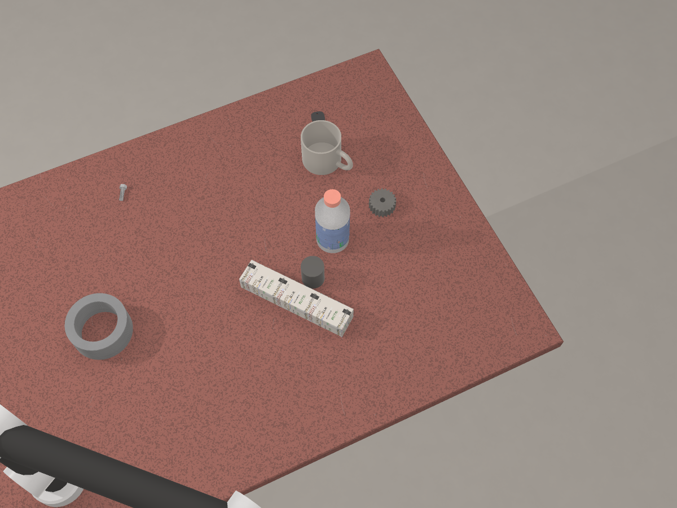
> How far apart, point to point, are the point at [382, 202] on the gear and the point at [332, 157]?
0.4 feet
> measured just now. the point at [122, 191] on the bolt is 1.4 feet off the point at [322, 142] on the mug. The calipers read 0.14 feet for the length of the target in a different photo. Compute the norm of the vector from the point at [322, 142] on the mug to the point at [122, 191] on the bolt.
1.4 feet
